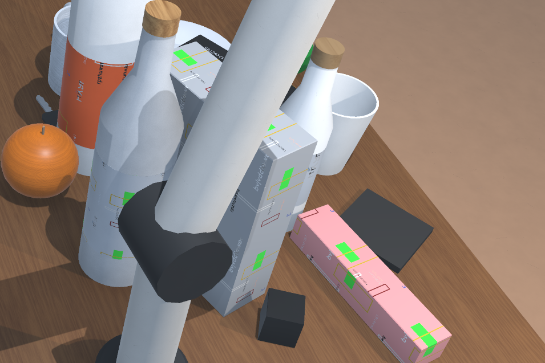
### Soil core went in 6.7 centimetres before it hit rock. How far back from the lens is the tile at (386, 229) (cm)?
108 centimetres

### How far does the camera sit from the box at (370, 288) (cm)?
96 centimetres

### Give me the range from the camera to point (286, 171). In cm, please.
83 centimetres

